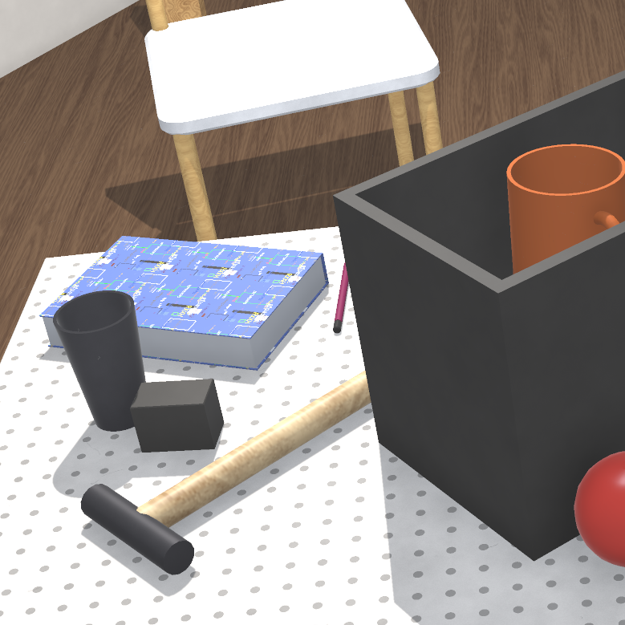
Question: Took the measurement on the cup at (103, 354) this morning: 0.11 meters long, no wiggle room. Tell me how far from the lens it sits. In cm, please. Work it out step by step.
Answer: Actual size ≈ 11.0 cm, as given
Edges: (90, 293), (111, 431)
Apparent size = √((111 − 90)² + (431 − 293)²) = 140 px
Focal length ≈ 1710 px
Distance from the camera = focal length × actual size / apparent size = 1710 × 11.0 / 140 = 134.4 cm
